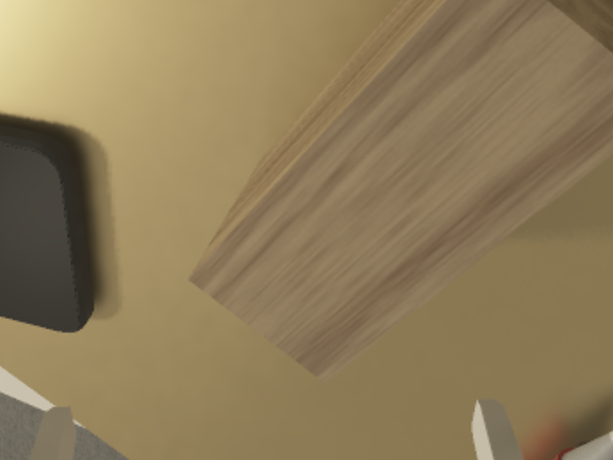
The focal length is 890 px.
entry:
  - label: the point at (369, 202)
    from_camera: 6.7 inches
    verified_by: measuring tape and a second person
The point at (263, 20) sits 8.3 inches from the camera.
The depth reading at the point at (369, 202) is 6.7 inches.
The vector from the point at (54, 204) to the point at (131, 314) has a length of 1.9 inches.
